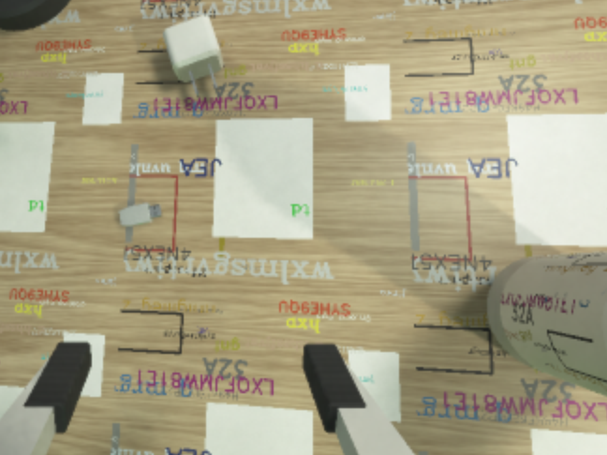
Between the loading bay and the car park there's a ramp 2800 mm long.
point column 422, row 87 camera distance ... 283 mm.
